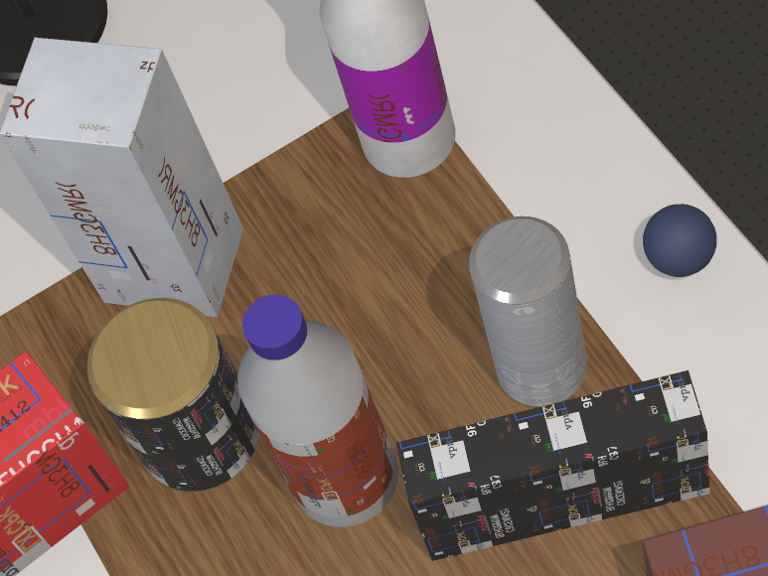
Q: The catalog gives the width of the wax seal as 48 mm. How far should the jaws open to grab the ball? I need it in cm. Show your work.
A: Distance ≈ 109.6 cm
Endpoints: (643, 240), (715, 240)
Size in the image = 715 − 643 = 72 px
Focal length ≈ 1900 px
Physical size = distance × size in the image / focal length = 109.6 × 72 / 1900 = 4.2 cm
